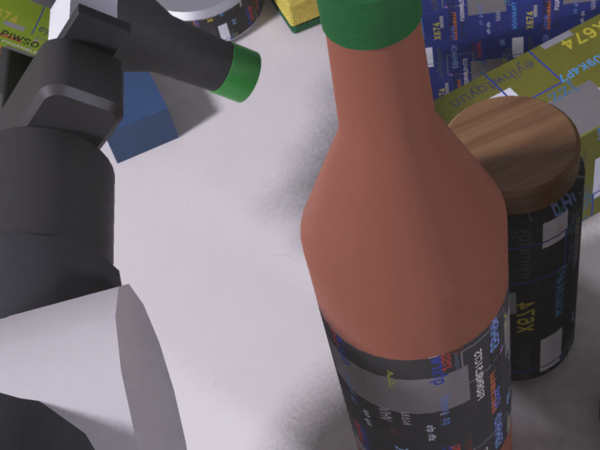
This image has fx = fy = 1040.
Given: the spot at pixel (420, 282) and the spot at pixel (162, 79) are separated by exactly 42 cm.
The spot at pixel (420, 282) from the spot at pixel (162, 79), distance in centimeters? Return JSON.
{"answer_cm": 42}
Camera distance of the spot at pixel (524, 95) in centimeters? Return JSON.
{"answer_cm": 56}
